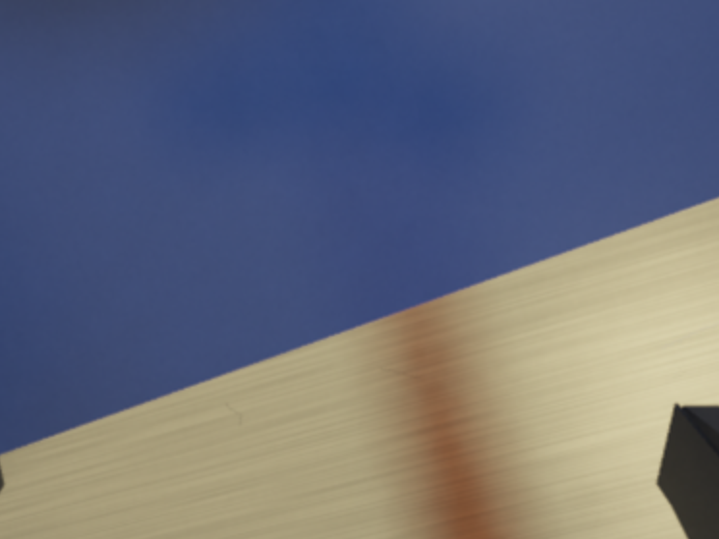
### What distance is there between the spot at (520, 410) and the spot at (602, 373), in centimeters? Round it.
3 centimeters

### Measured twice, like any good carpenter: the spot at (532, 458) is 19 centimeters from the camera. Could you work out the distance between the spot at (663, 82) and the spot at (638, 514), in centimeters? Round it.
14 centimeters

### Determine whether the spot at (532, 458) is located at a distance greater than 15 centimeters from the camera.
yes

